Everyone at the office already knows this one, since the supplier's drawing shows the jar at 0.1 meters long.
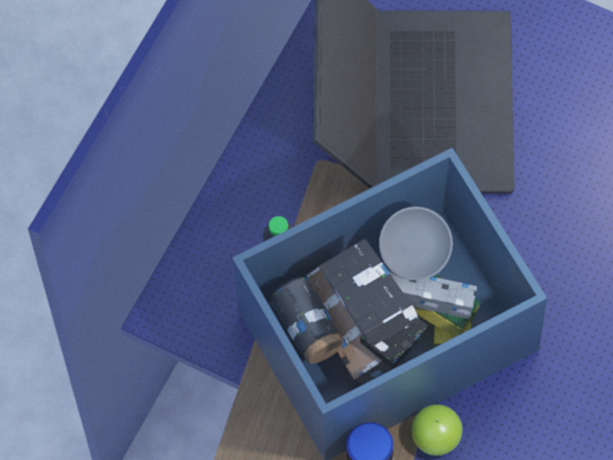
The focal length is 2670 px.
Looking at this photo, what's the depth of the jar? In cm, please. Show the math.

Physical size = 10.0 cm (as stated)
Edges: (285, 282), (328, 356)
Apparent size = √((328 − 285)² + (356 − 282)²) = 86 px
Depth = focal length × physical size / apparent size = 2670 × 10.0 / 86 = 310.5 cm
